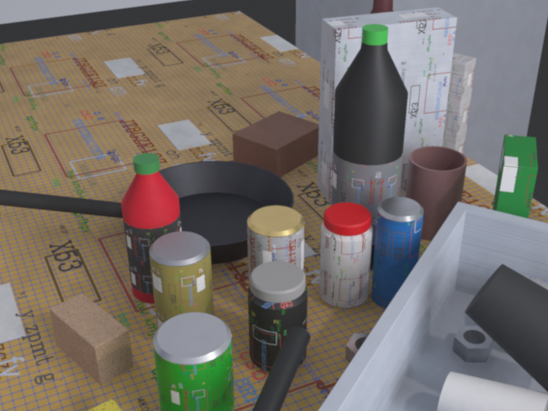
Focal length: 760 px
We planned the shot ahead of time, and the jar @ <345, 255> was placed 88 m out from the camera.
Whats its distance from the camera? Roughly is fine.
I think there's been a mix-up: it looks like 88 cm, not 88 m.
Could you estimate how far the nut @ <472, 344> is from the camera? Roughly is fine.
83 cm
